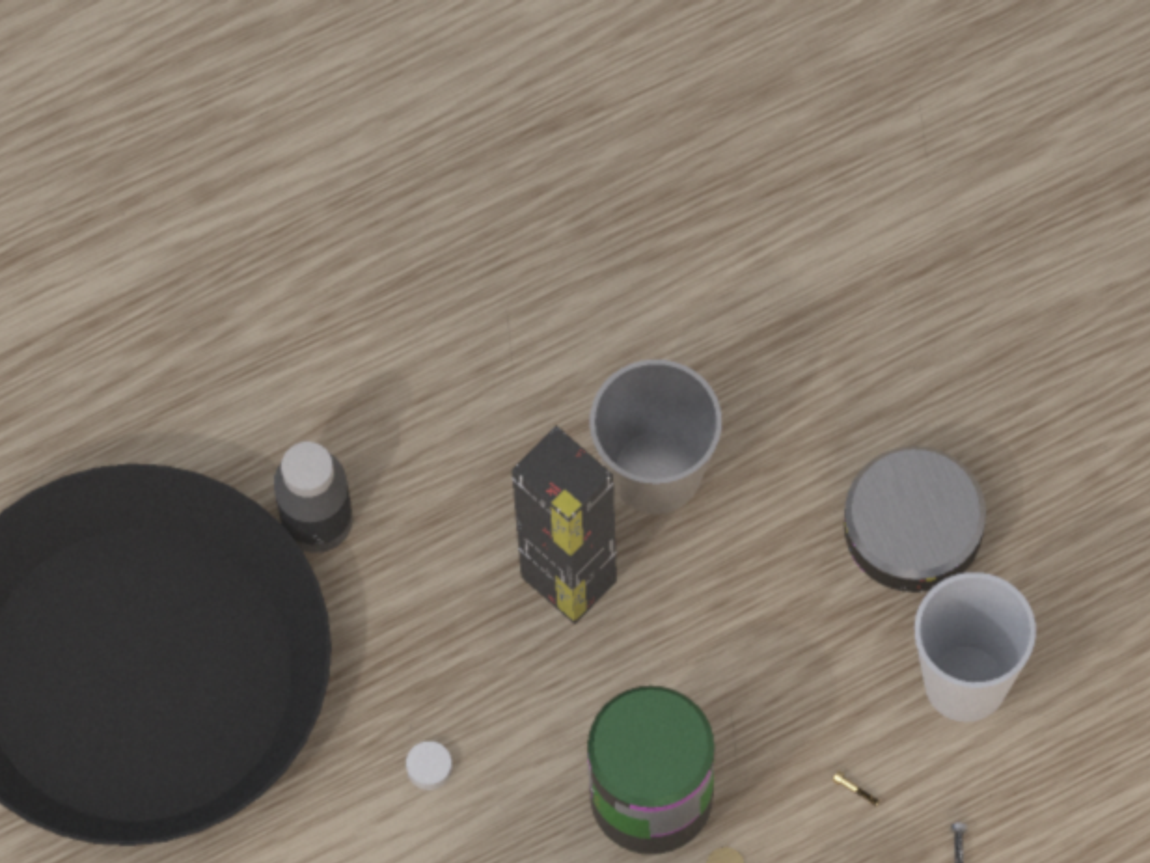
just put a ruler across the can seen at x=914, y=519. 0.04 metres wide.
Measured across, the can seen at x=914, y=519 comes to 0.04 metres.
